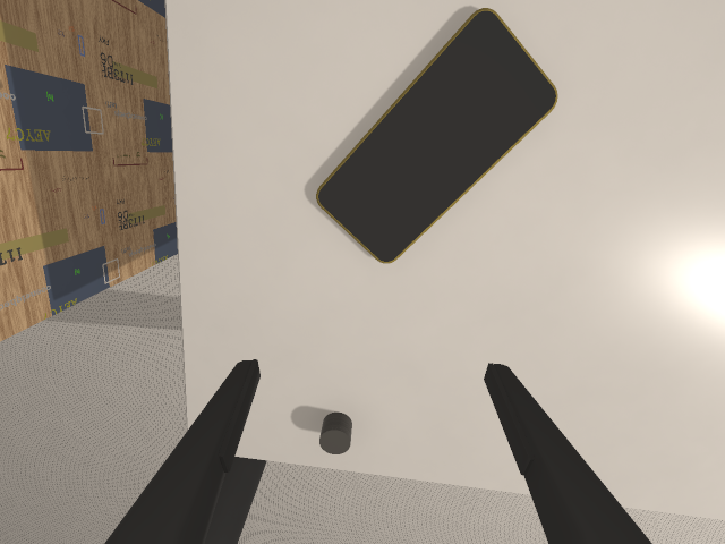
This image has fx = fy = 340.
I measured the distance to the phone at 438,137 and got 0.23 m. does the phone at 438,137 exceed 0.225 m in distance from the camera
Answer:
yes
